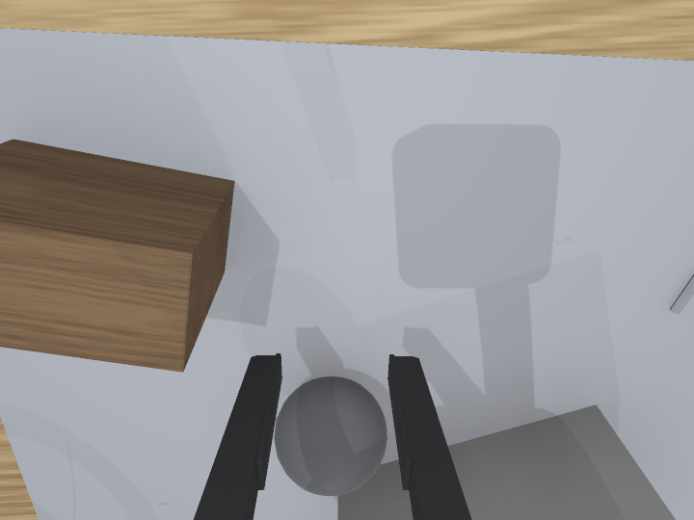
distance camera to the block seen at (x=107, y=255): 93 millimeters
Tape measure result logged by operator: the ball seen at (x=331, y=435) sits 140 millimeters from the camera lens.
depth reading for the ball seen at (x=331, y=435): 140 millimeters
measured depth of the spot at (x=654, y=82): 129 millimeters
